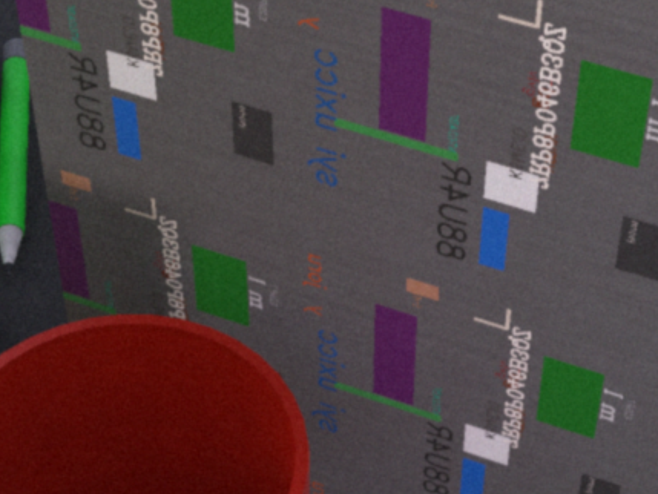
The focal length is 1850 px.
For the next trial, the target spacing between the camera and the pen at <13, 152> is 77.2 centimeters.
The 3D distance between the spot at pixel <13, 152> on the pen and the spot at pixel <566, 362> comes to 25.2 centimeters.
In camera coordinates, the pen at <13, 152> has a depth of 62 centimeters.
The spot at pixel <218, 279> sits 46.8 centimeters from the camera.
